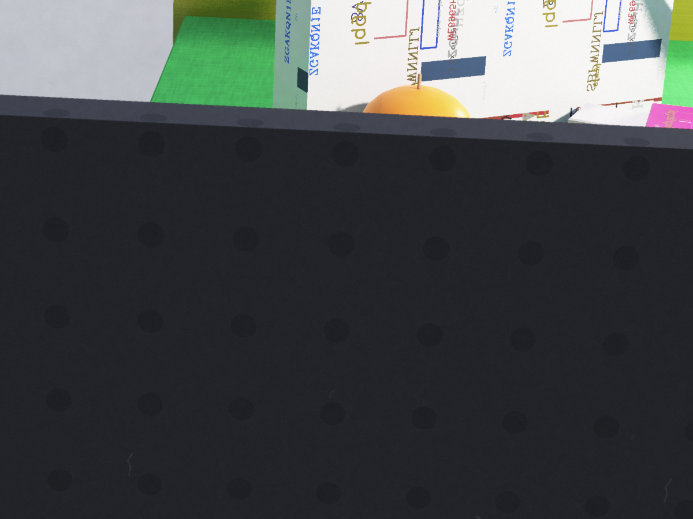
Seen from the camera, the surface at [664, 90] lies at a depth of 143.1 cm.
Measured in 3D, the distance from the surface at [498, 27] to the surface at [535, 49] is 3.7 cm.
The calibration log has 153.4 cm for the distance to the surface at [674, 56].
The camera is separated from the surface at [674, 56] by 153.4 cm.
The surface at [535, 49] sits 122.6 cm from the camera.
